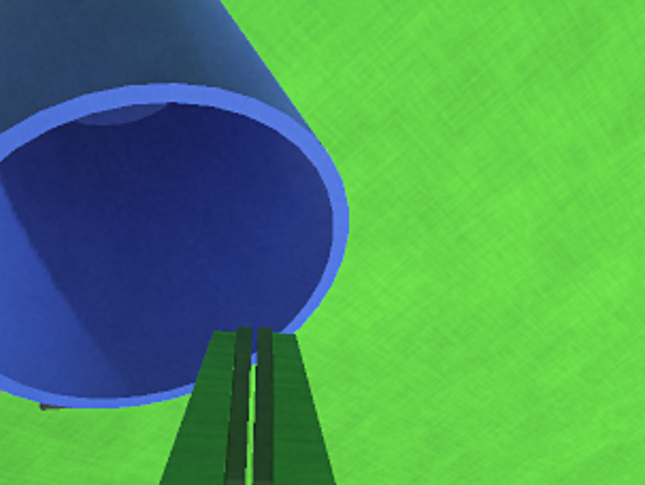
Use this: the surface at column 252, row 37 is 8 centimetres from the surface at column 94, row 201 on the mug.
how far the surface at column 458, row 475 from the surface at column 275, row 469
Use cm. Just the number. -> 46.7
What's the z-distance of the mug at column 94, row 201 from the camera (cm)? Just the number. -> 16
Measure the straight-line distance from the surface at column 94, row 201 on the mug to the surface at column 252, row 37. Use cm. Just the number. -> 8
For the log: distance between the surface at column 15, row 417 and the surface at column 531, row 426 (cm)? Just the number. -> 36.6
